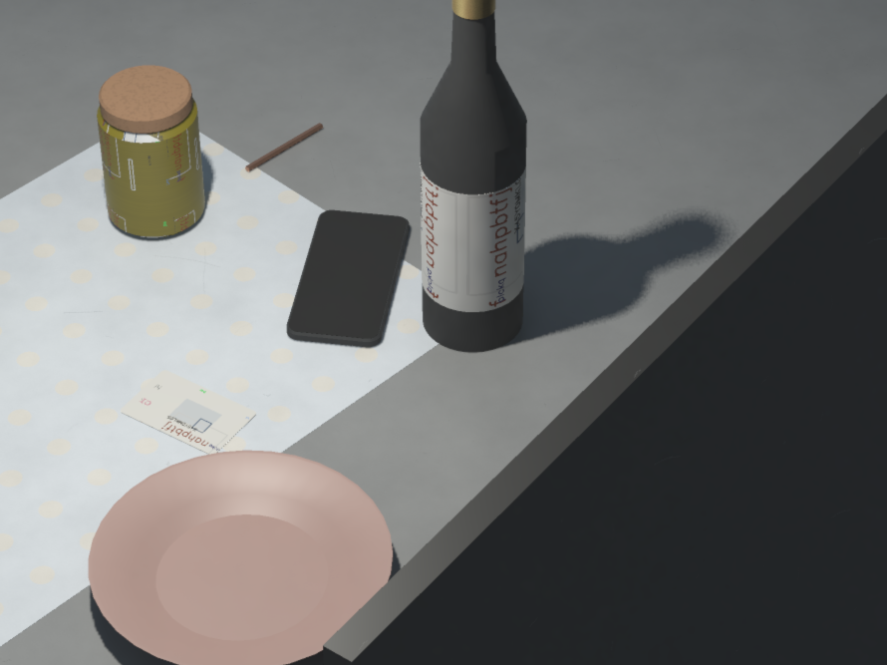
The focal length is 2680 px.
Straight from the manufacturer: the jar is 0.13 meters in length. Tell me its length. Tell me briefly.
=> 0.13 meters.
